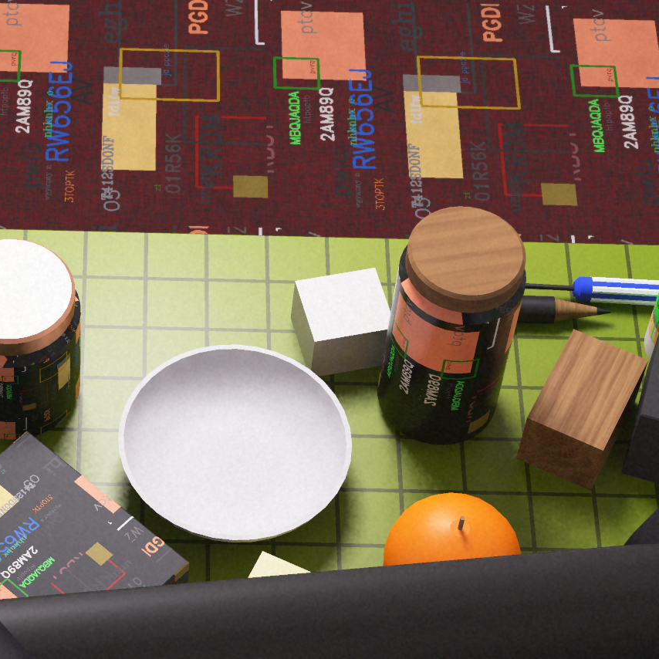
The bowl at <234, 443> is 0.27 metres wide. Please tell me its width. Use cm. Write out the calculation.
Actual span = 27.0 cm (given)
So the width is 27.0 cm.
